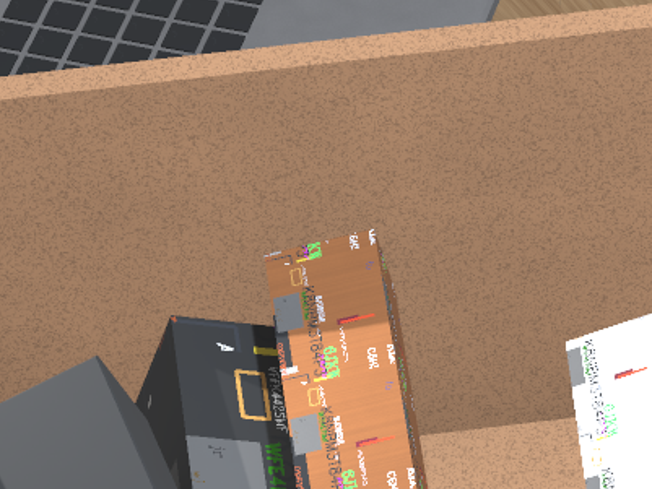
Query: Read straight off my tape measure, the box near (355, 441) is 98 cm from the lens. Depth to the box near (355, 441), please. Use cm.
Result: 98 cm.
